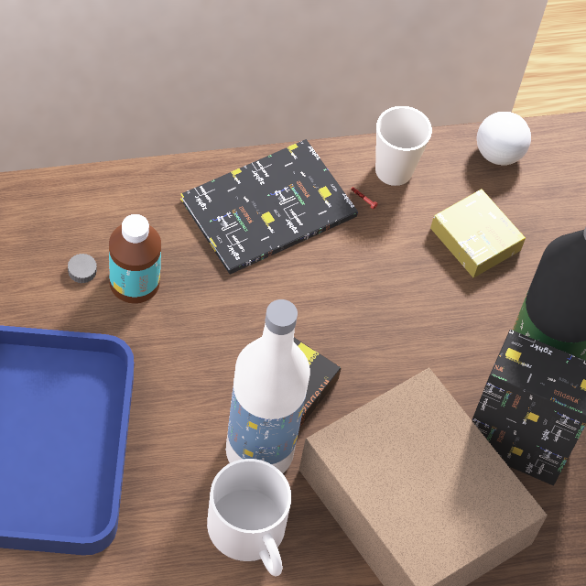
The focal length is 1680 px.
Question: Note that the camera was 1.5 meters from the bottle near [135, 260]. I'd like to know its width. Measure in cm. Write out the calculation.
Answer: Distance ~ 150.0 cm (your figure)
Opposite edges: (109, 258), (160, 258)
Size in the image = 160 - 109 = 51 px
Actual size = distance * size in the image / focal length = 150.0 * 51 / 1680 = 4.6 cm
